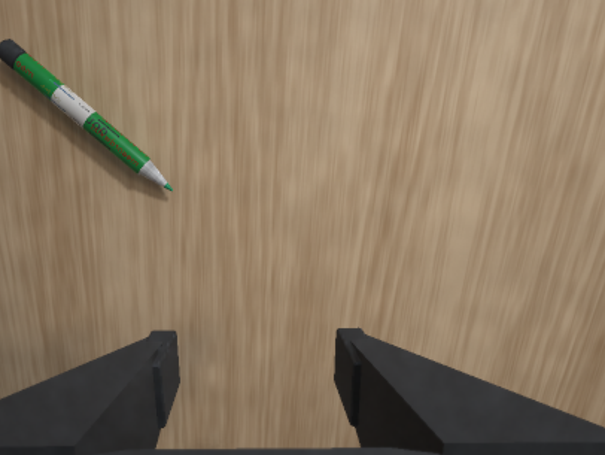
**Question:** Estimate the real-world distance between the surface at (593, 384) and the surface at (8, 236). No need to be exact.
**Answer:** 33 centimetres.

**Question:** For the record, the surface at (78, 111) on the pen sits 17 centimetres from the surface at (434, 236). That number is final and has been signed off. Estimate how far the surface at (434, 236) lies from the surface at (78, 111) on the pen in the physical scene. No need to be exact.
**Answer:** 17 centimetres.

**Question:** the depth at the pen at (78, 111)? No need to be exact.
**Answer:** 17 centimetres.

